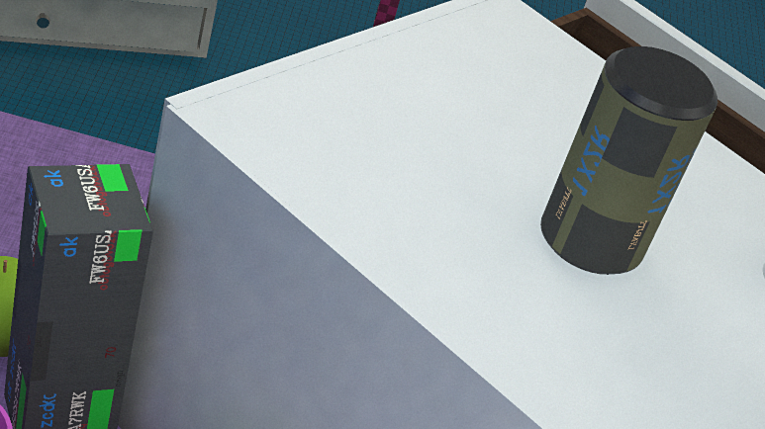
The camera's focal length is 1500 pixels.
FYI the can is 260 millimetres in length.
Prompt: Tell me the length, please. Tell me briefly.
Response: The true length of the can, not its pixel size, is 260 millimetres.

